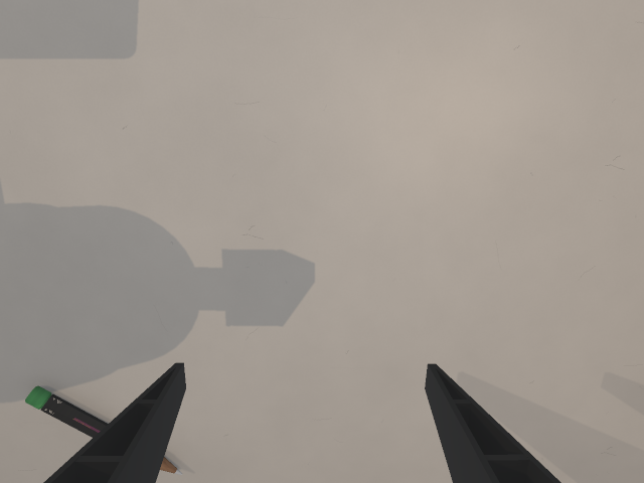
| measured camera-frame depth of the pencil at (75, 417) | 26.3 cm |
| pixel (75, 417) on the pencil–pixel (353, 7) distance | 26.5 cm |
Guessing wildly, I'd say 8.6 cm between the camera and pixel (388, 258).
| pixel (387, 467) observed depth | 29.1 cm |
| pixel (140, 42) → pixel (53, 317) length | 15.4 cm |
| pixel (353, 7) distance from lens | 20.3 cm |
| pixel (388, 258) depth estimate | 24.4 cm |
